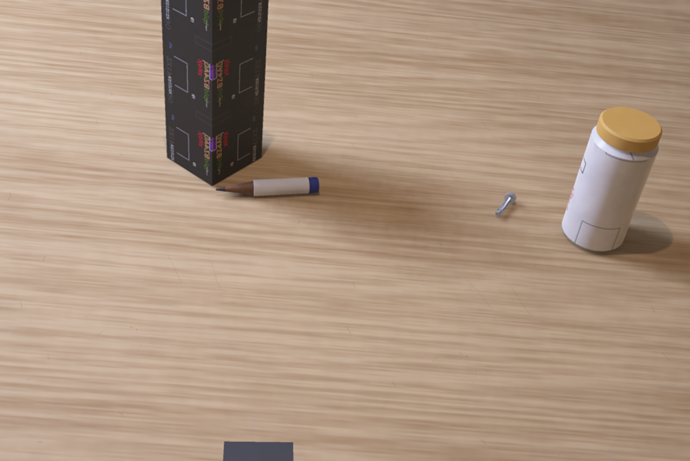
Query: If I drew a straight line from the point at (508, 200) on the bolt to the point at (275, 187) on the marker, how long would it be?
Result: I get 243 millimetres.
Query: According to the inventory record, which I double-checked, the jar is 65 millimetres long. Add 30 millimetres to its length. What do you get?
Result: That would be 95 millimetres.
